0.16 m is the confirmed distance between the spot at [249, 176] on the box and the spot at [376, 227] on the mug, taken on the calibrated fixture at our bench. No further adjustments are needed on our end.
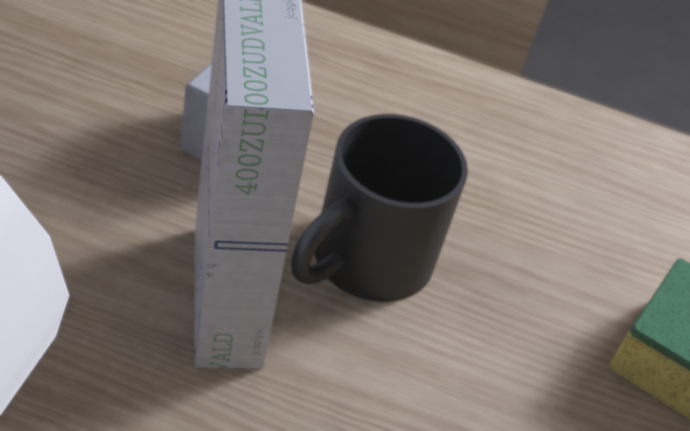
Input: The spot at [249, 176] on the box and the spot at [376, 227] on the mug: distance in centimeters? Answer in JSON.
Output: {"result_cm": 16}
